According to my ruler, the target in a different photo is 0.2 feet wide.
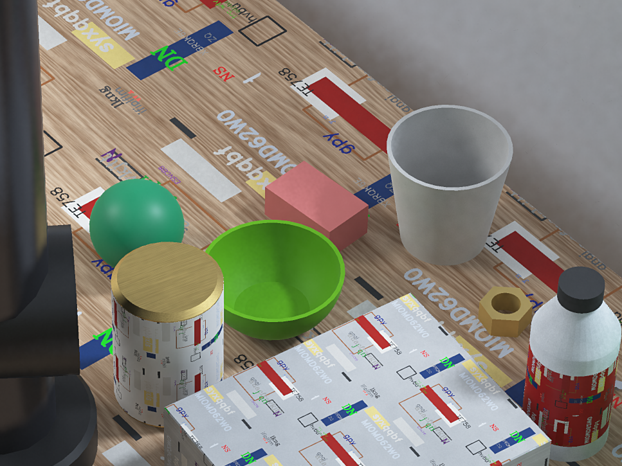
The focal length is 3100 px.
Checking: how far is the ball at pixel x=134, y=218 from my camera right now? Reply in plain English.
Measured from the camera, the ball at pixel x=134, y=218 is 7 feet away.
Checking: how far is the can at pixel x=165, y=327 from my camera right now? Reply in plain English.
The z-distance from the camera to the can at pixel x=165, y=327 is 6.6 feet.
